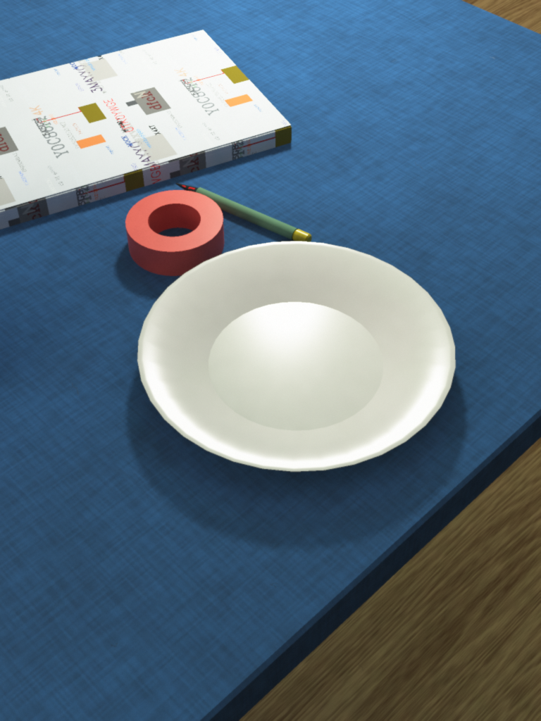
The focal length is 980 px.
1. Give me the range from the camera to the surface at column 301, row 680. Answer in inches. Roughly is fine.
47 inches.
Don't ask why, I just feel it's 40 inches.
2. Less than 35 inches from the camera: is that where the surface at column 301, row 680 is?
No.
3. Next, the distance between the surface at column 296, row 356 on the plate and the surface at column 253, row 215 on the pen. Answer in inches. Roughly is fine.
5 inches.
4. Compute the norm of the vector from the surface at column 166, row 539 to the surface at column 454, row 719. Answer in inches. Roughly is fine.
32 inches.
